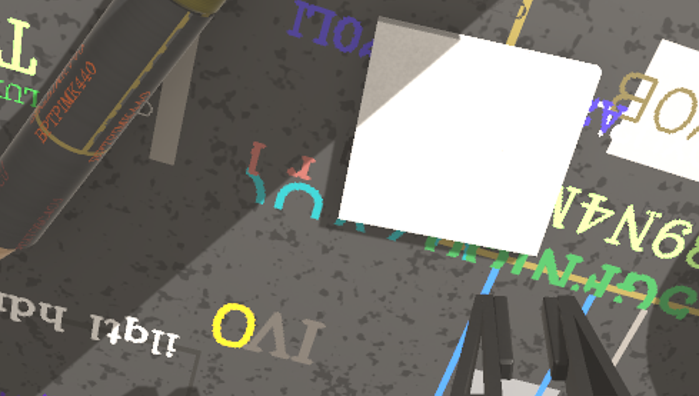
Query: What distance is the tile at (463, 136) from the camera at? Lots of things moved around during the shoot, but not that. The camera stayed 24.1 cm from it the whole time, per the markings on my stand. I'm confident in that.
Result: 24.1 cm
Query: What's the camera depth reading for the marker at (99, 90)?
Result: 22.5 cm
